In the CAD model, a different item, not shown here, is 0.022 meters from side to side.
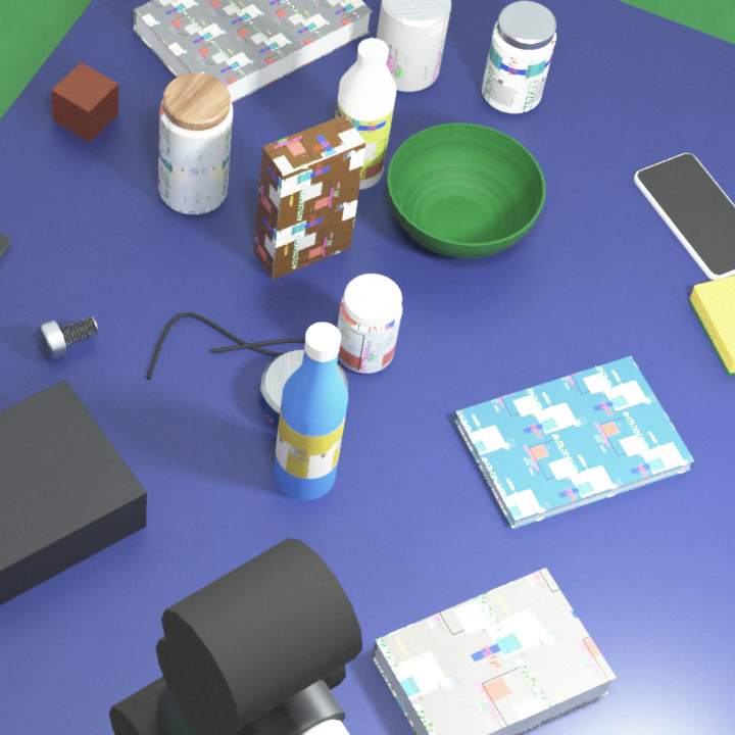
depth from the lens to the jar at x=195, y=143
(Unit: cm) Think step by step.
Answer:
True span: about 7.1 cm
Edge pixels: (159, 142), (229, 144)
Apparent span = sqrt((229 - 159)^2 + (144 - 142)^2) = 70 px
Focal length: about 2030 px
Distance = focal length * true span / apparent span = 2030 * 7.1 / 70 = 205.9 cm
